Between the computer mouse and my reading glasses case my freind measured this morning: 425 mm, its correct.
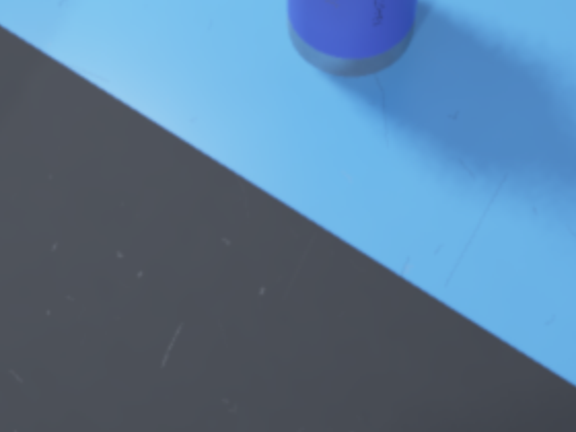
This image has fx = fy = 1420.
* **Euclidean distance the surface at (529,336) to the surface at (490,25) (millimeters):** 154
